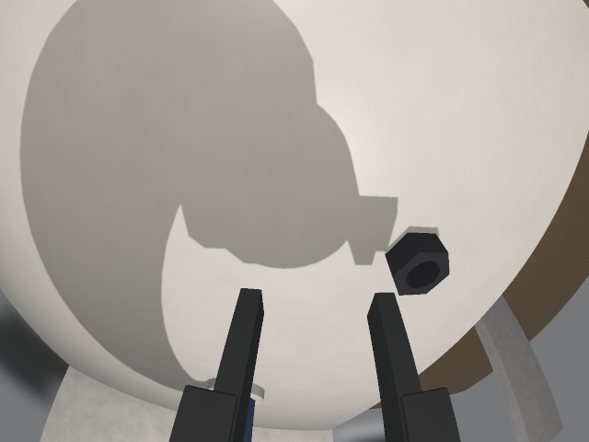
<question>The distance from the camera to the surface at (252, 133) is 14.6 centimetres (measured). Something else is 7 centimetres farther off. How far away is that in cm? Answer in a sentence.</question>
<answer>That comes to 21.6 centimetres.</answer>
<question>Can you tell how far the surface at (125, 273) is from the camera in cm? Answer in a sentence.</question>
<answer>Relative to the camera, the surface at (125, 273) sits at a depth of 22.5 centimetres.</answer>
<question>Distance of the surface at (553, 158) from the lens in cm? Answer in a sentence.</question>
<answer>Along the camera's viewing axis, the surface at (553, 158) is 13.5 centimetres out.</answer>
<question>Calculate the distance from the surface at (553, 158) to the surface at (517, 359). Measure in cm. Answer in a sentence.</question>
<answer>Measured in 3D, the distance from the surface at (553, 158) to the surface at (517, 359) is 242.4 centimetres.</answer>
